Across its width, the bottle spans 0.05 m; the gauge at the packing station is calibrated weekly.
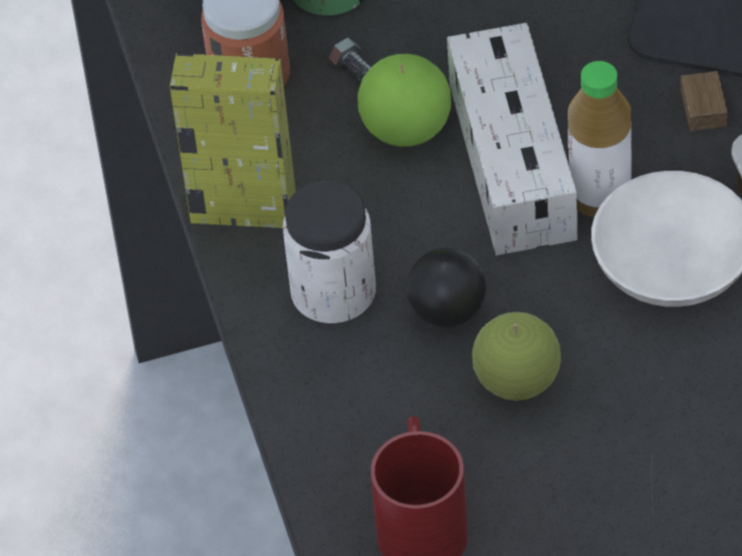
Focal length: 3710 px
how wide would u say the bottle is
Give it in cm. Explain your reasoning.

Actual size ≈ 5.0 cm (your figure)
So the width is 5.0 cm.
